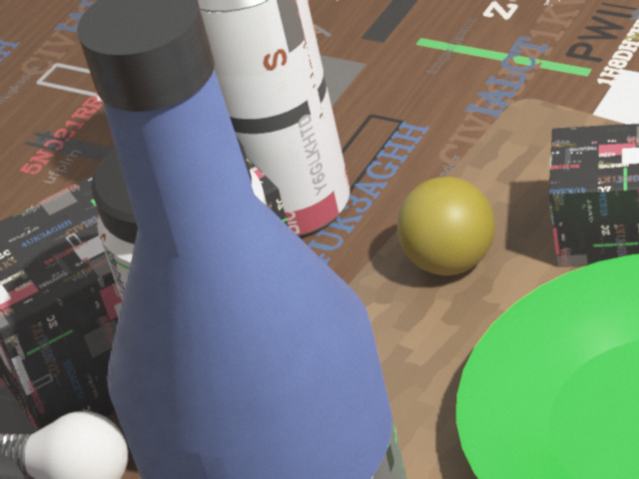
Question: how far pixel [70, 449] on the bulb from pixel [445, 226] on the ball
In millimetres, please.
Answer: 182 mm.

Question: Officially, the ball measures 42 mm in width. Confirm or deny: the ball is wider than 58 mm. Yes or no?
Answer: No.

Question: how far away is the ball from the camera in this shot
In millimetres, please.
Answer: 777 mm.

